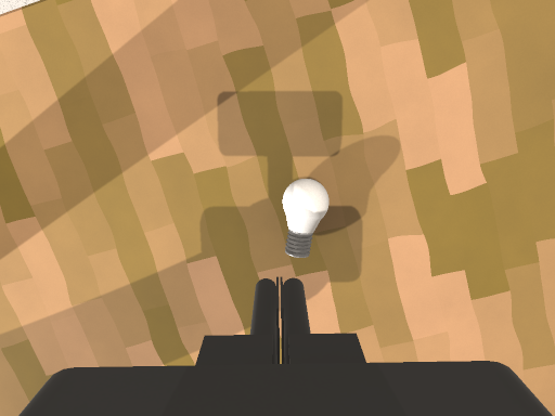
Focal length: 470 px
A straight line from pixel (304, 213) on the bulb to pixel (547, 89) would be 169 millimetres long.
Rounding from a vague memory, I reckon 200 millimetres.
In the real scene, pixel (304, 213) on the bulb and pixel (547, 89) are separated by 169 millimetres, point to point.
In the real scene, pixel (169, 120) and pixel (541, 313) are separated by 287 millimetres, point to point.
